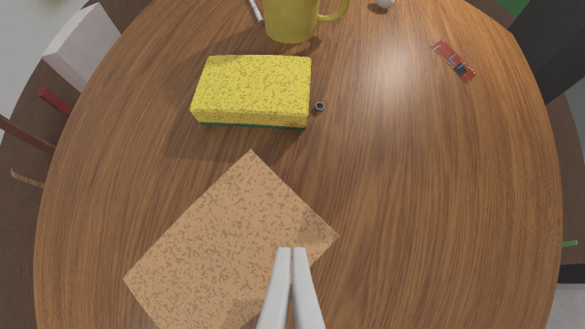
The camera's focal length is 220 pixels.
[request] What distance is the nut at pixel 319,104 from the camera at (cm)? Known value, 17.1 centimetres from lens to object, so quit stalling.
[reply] 17.1 cm
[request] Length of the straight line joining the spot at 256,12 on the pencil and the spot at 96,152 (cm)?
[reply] 23.4 cm
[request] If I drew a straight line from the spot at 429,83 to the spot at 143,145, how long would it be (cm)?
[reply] 28.6 cm
